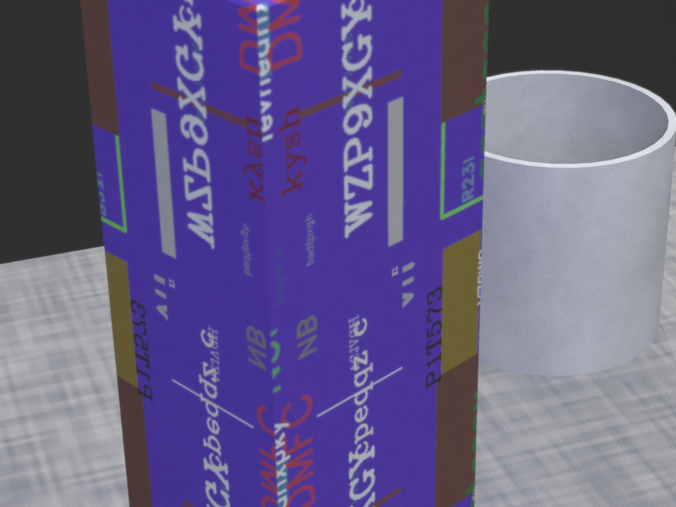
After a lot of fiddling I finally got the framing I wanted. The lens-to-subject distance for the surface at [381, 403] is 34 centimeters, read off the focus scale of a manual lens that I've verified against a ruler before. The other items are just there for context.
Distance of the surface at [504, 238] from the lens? That's 45.6 centimeters.
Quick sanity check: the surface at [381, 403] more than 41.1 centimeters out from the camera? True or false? False
